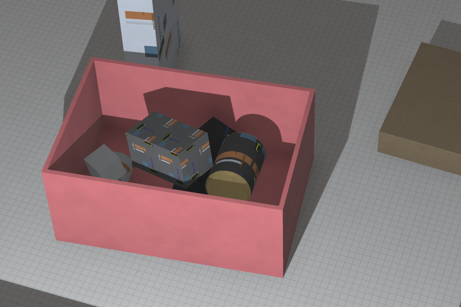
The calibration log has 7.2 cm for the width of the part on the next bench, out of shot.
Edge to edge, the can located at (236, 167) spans 7 cm.
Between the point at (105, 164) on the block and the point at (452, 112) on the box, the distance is 60 cm.
